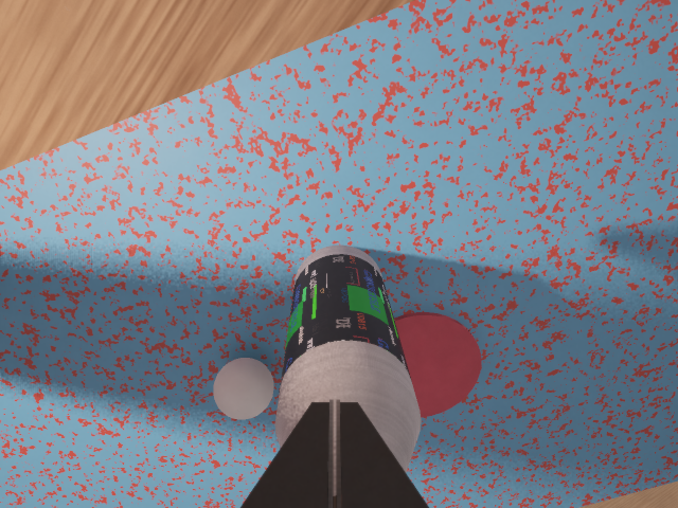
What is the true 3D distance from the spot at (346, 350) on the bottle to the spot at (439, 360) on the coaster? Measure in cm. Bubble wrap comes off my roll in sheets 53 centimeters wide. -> about 15.7 centimeters
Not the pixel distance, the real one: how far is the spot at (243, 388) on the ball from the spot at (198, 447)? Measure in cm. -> about 10.4 centimeters
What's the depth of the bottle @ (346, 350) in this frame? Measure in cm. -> about 17.3 centimeters
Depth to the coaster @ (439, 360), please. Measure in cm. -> about 30.9 centimeters
